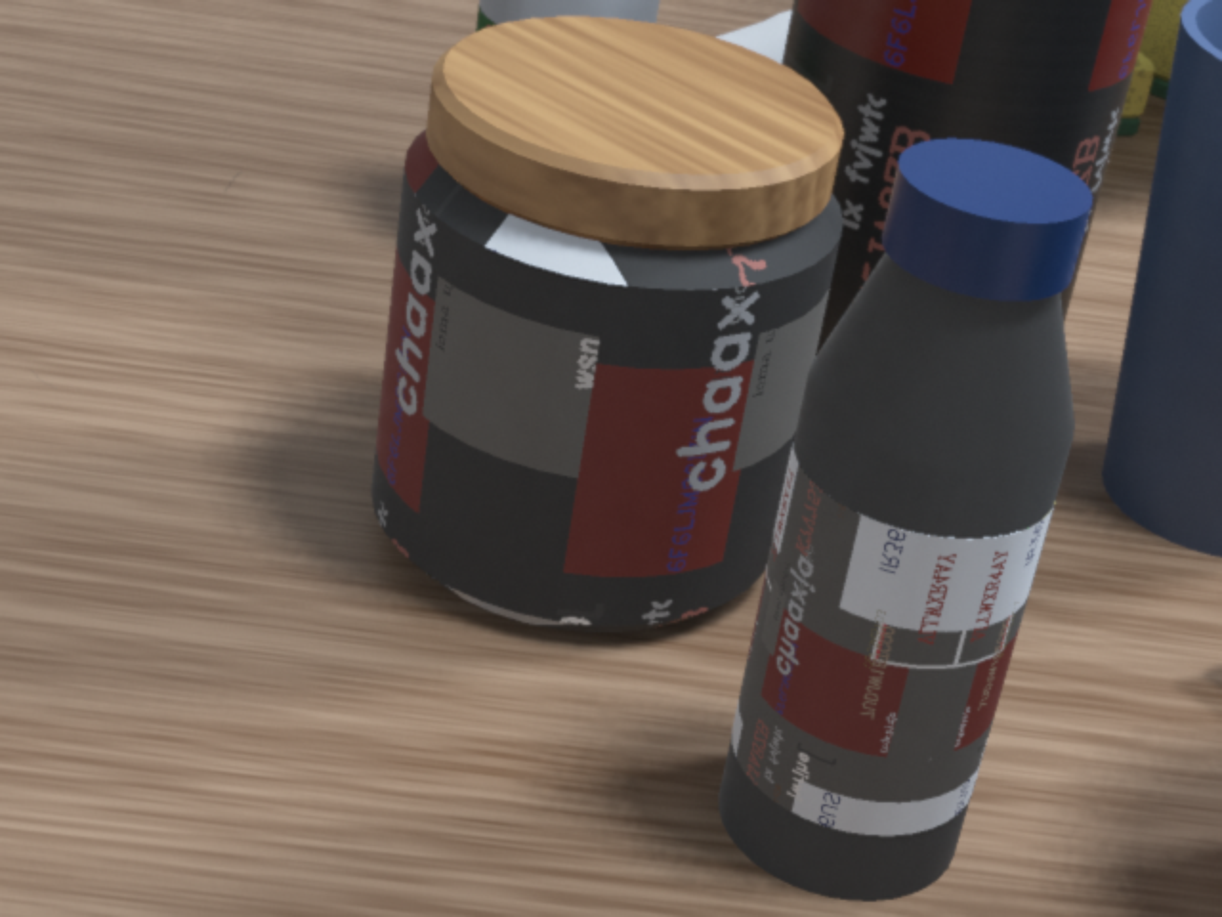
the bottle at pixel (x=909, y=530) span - 0.13 m
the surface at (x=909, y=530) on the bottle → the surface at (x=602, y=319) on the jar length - 0.08 m
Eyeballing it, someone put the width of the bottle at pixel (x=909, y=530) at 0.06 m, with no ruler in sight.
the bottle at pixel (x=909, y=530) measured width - 0.04 m
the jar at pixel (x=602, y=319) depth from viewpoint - 0.41 m
